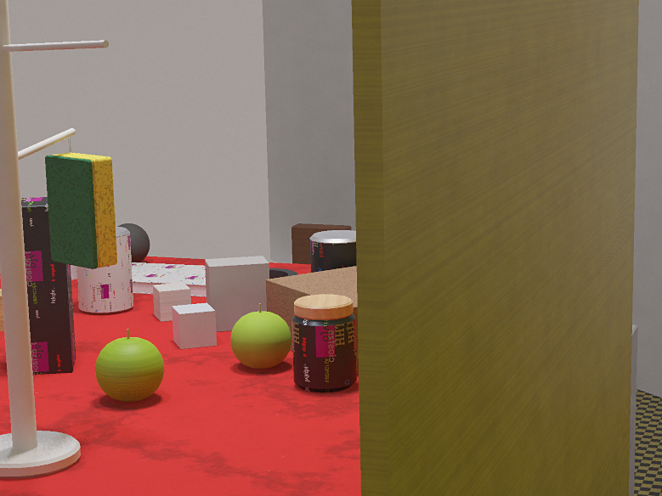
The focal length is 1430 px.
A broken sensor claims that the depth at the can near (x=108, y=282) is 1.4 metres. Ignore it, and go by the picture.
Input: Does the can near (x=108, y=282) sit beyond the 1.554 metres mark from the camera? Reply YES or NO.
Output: YES.
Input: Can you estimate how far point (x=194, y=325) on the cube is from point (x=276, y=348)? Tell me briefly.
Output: 0.16 metres or so.
